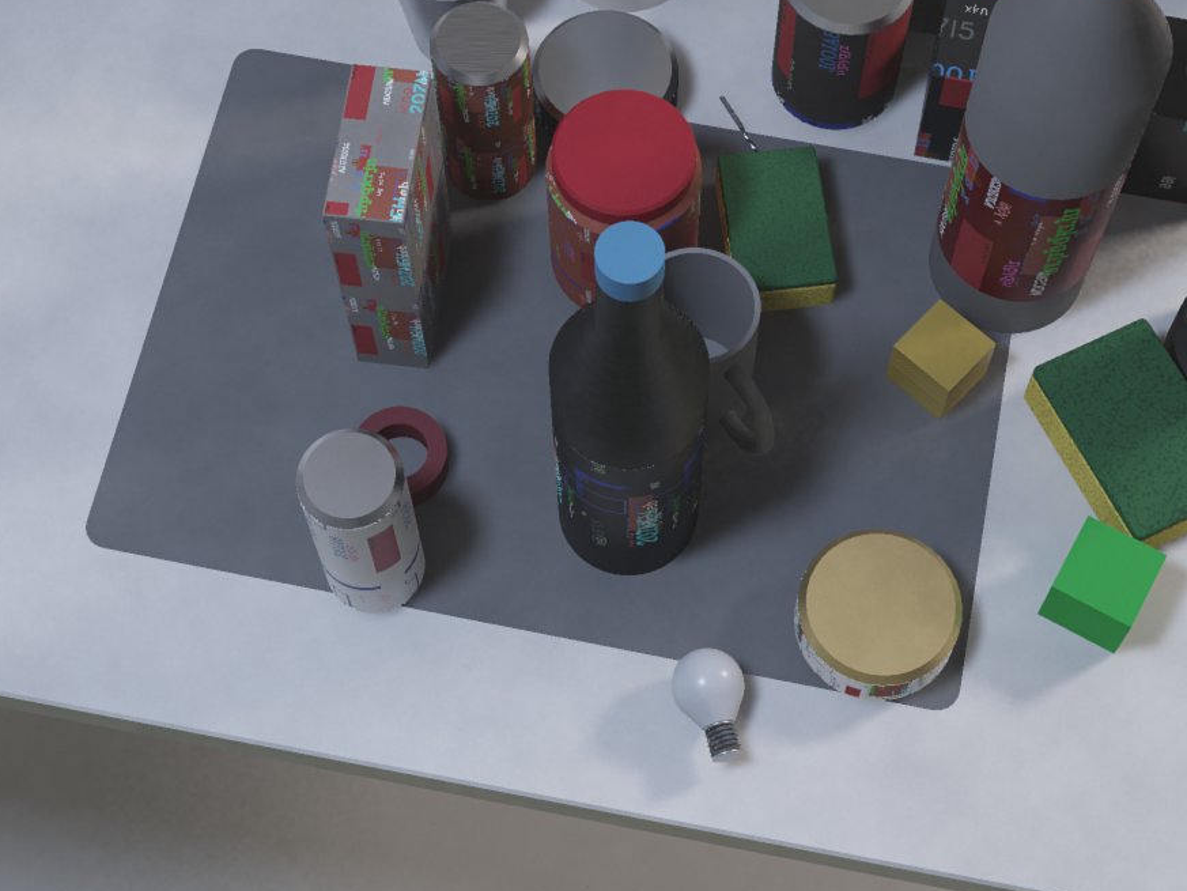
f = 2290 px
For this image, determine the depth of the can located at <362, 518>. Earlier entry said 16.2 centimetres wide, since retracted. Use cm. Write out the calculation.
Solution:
True span ≈ 5.0 cm
Edge pixels: (313, 537), (411, 504)
Span in pixels = √((411 − 313)² + (537 − 504)²) = 103 px
Depth = focal length × true span ÷ span in pixels = 2290 × 5.0 ÷ 103 = 111.2 cm
